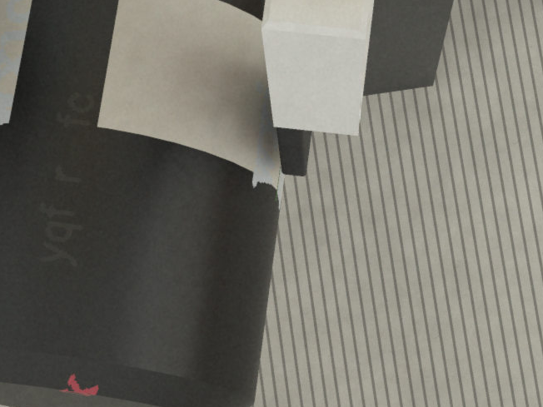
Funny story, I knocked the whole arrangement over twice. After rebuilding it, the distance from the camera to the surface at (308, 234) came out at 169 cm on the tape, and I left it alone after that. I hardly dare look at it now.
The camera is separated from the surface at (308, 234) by 169 cm.
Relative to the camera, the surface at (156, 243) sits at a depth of 36 cm.
